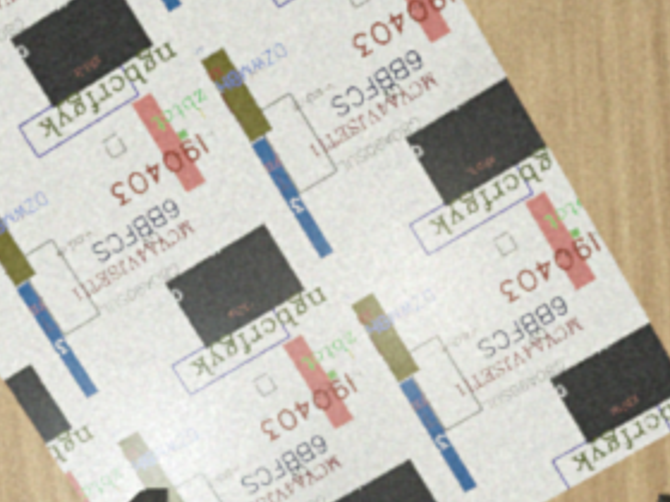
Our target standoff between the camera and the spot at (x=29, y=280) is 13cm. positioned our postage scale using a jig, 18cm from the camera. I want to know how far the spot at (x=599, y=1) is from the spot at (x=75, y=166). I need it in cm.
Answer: 19cm.
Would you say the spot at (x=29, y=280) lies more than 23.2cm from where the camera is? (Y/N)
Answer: Y.
